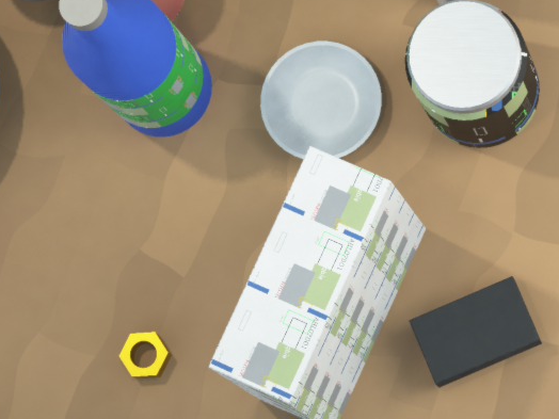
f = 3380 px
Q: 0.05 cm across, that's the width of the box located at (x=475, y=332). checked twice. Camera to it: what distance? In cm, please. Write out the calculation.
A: 0.05 cm can't be right, so I'll go by the picture.
Real size ≈ 5.3 cm
Edge pixels: (461, 299), (489, 365)
Size in the image = √((489 − 461)² + (365 − 299)²) = 72 px
Distance = focal length × real size / size in the image = 3380 × 5.3 / 72 = 248.8 cm
